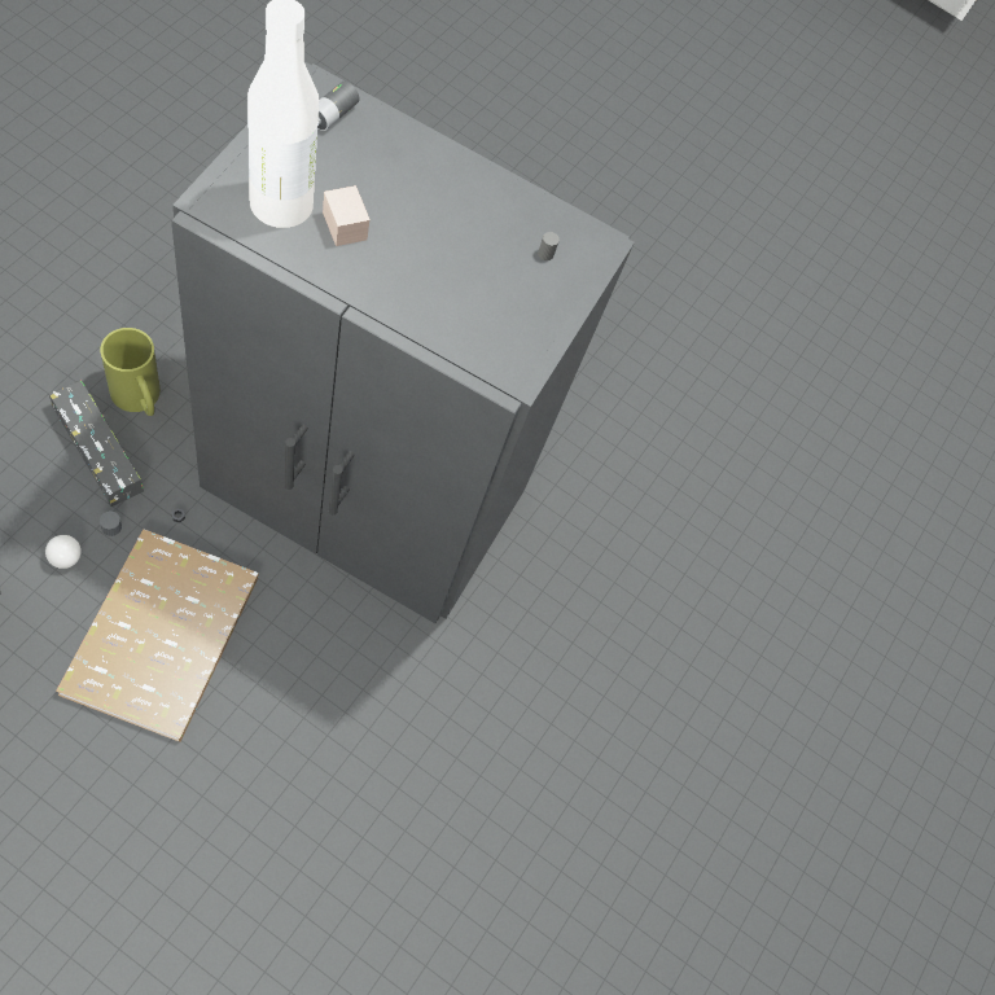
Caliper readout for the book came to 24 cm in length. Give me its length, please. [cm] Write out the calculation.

Actual span = 24.0 cm (as stated)
So the length is 24.0 cm.
